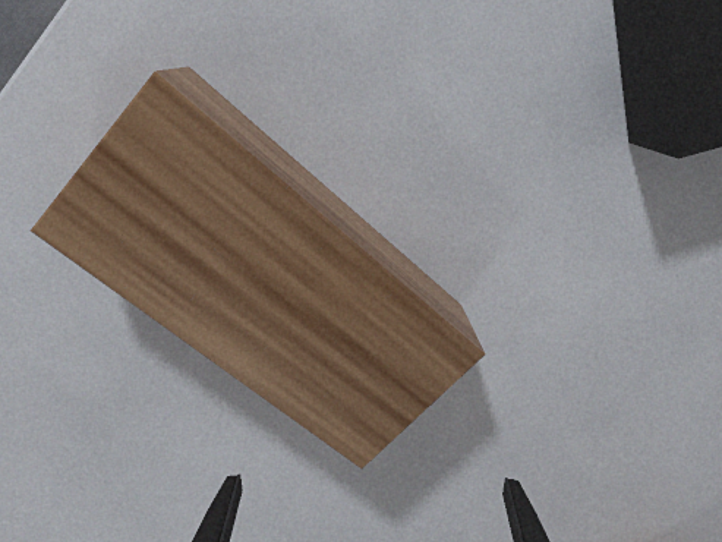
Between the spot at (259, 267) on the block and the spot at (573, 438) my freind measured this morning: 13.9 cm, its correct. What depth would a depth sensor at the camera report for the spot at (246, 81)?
about 16.6 cm
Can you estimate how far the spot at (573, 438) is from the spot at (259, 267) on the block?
13.9 cm
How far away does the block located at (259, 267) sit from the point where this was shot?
about 15 cm
